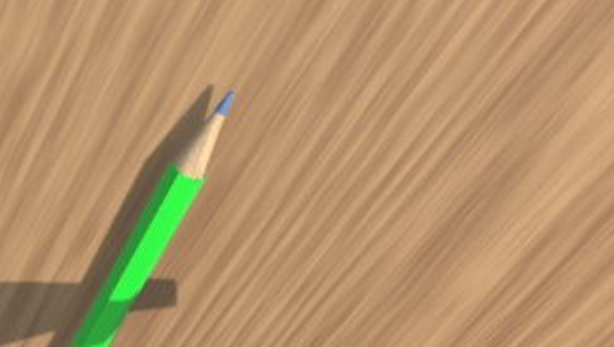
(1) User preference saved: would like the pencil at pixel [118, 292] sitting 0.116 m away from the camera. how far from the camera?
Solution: approx. 0.157 m
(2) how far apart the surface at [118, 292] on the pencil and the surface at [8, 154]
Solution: approx. 0.036 m
